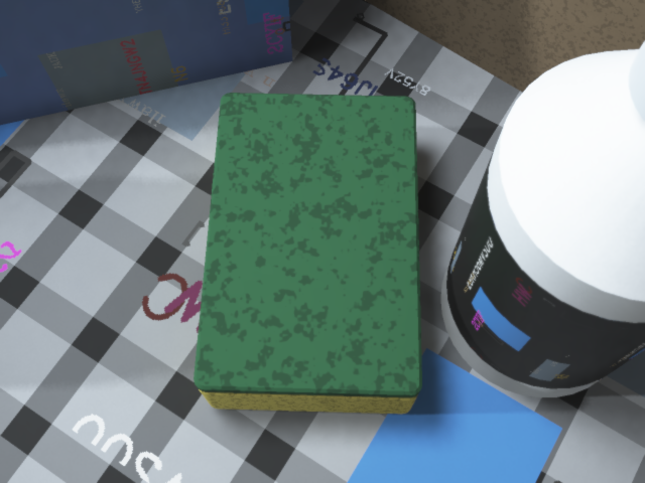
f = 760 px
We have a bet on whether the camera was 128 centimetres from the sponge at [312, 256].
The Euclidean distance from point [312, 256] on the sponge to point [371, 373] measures 4 centimetres.
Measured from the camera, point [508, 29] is 29 centimetres away.
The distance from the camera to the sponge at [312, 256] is 25 centimetres.
